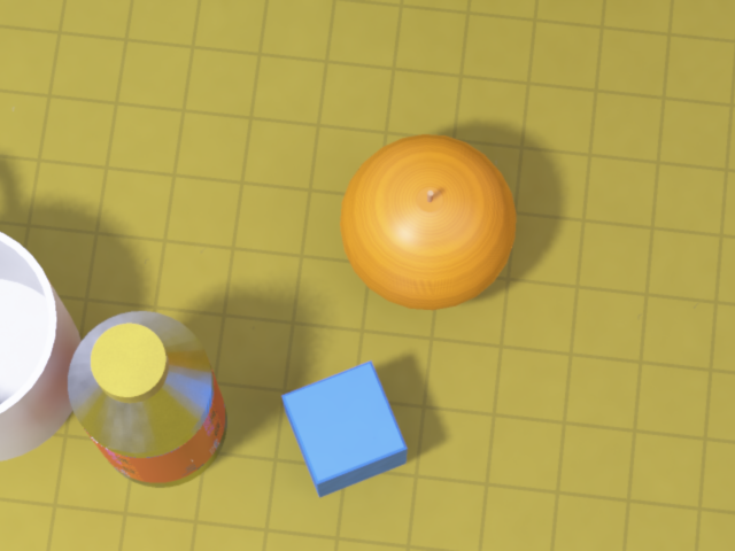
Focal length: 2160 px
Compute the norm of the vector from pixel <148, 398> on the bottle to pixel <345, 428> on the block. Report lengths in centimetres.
~11.2 cm
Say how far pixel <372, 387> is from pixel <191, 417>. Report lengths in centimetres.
It's about 9.8 cm.
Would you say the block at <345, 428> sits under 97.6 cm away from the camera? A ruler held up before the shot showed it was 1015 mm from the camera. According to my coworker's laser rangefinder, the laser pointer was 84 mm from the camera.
Nope
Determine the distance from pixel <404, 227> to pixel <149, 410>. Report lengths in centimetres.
15.5 cm
